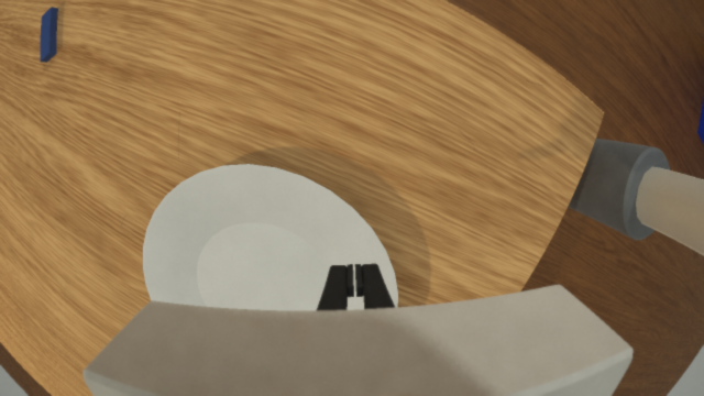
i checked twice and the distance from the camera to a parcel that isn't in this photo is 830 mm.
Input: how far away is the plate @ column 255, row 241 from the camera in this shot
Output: 204 mm.
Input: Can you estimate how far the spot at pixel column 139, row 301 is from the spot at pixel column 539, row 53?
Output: 1184 mm.
